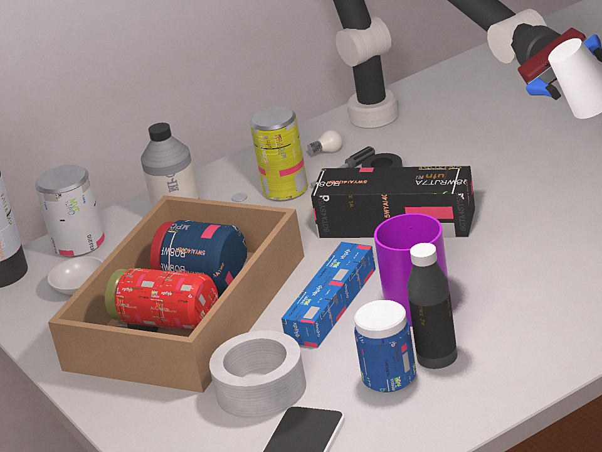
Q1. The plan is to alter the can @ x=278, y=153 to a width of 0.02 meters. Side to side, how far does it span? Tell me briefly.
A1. Approximately 0.06 meters.

